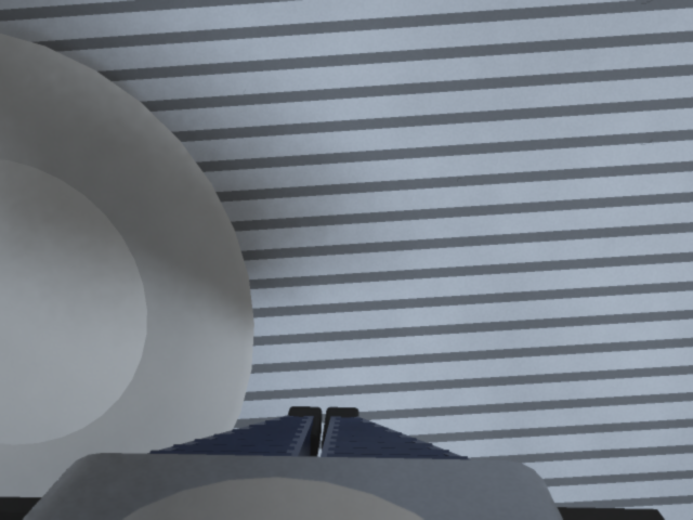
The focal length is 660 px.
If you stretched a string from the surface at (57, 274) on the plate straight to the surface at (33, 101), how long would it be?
5.6 centimeters
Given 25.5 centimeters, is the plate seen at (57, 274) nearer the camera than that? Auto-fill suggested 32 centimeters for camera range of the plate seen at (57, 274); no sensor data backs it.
Yes
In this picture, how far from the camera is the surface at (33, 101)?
20 centimeters
